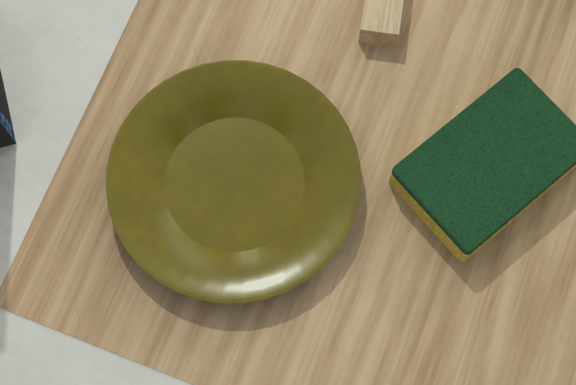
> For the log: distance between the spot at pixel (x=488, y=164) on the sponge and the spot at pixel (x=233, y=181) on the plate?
0.158 meters
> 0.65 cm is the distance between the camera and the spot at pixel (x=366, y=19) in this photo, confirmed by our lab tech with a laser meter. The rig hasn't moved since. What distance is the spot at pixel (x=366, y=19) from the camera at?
About 0.65 meters, going by the photo. Is 0.65 cm a typo?
